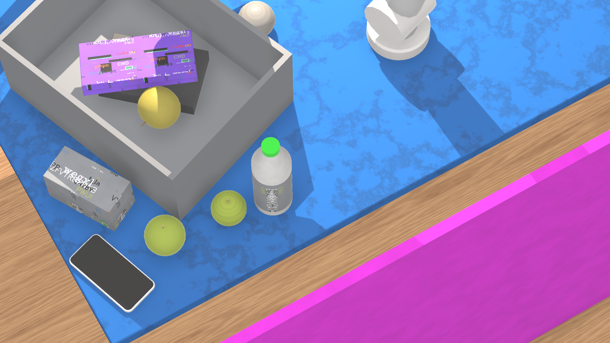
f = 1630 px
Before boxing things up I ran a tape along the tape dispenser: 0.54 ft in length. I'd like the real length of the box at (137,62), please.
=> 0.6 ft
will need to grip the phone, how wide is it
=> 0.2 ft
